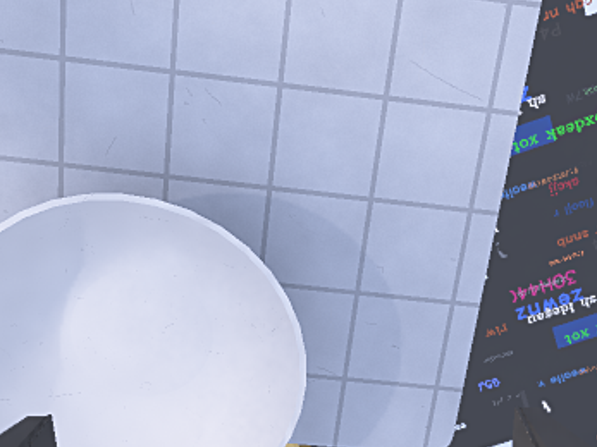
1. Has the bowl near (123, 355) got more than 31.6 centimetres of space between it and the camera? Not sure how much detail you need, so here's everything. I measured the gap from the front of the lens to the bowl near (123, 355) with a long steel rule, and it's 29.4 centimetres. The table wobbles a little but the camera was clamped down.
No.
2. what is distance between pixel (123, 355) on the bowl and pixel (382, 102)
Around 16.4 centimetres.
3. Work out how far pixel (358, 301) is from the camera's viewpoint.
Around 28.8 centimetres.
